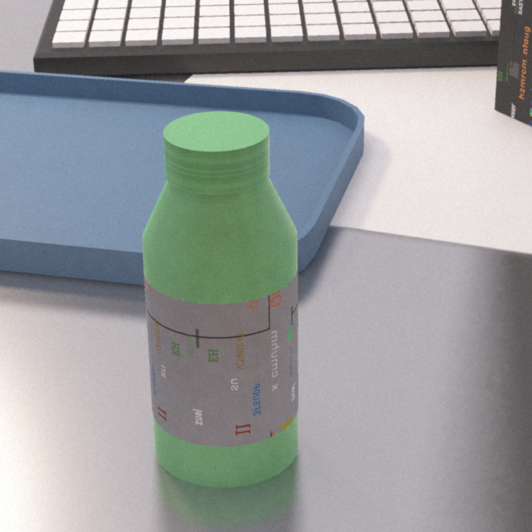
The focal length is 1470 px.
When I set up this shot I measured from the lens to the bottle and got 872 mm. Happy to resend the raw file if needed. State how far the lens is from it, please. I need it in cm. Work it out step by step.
Depth = 87.2 cm (from the question)
There's nothing to calculate: the depth is 87.2 cm.
